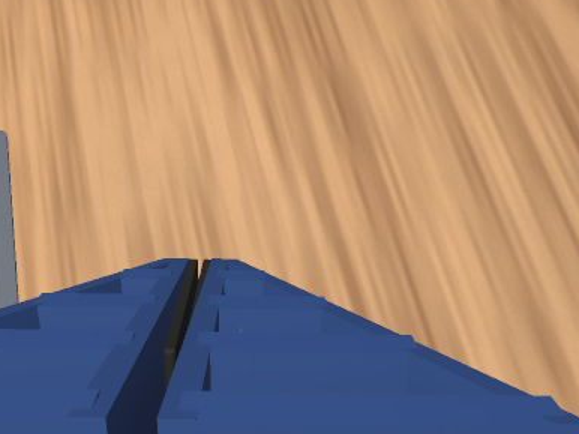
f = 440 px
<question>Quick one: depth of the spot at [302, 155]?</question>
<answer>The distance from the camera to the spot at [302, 155] is 11.8 cm.</answer>
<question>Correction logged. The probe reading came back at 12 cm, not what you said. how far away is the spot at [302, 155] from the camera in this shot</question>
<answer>The distance between the lens and the spot at [302, 155] is 12 cm.</answer>
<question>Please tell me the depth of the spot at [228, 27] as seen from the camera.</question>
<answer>Measured from the camera, the spot at [228, 27] is 12.7 cm away.</answer>
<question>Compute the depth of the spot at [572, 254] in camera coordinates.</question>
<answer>The depth of the spot at [572, 254] is 11.3 cm.</answer>
